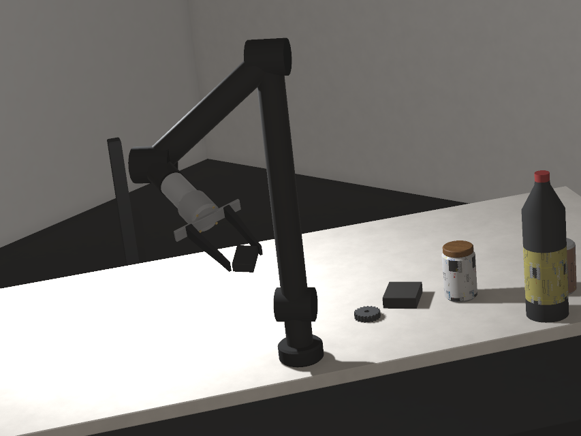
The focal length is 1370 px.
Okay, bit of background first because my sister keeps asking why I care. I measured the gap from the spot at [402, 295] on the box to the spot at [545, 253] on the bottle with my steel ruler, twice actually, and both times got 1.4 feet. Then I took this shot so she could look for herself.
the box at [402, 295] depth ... 11.9 feet
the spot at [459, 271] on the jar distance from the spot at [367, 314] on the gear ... 0.9 feet
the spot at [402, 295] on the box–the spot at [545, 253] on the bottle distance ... 1.4 feet
